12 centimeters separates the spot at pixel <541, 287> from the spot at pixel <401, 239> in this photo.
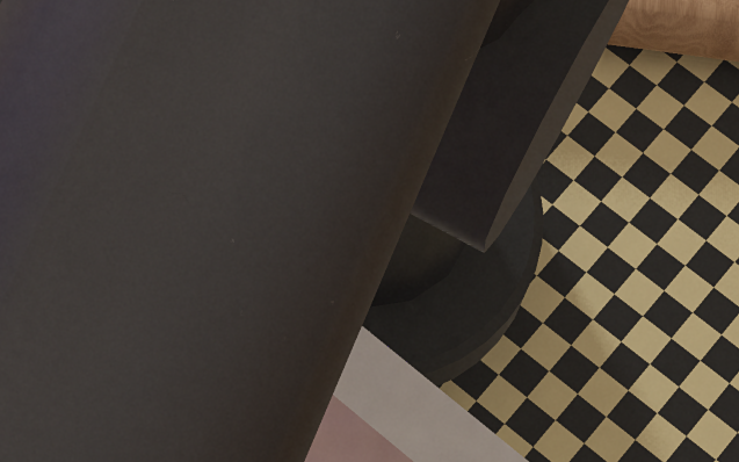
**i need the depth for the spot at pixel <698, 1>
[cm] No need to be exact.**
68 centimeters

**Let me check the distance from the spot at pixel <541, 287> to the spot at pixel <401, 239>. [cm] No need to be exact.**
12 centimeters

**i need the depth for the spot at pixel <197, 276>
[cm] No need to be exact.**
24 centimeters

